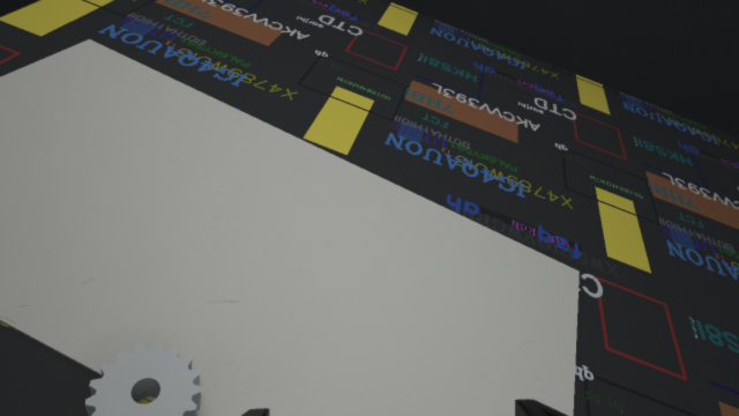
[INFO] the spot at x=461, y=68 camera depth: 70.1 cm.
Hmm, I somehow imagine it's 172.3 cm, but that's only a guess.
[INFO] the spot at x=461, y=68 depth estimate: 70.1 cm.
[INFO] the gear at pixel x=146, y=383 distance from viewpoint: 26.5 cm.
